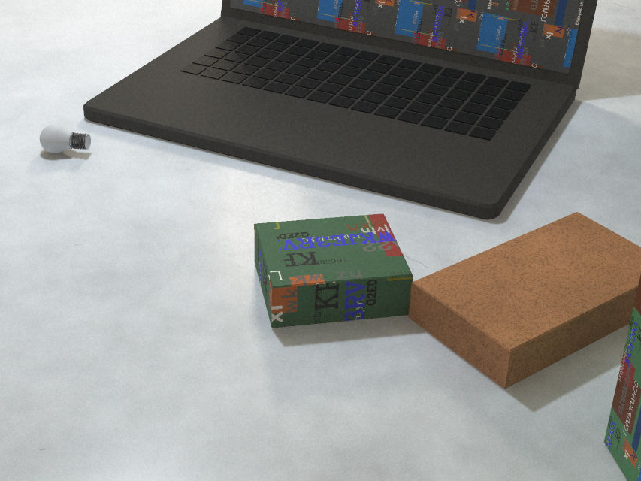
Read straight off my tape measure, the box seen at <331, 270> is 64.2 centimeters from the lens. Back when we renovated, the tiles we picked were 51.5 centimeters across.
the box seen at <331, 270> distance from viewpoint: 64.2 centimeters.
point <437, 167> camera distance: 79.1 centimeters.
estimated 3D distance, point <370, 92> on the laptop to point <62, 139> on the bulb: 25.2 centimeters.
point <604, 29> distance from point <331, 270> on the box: 55.3 centimeters.
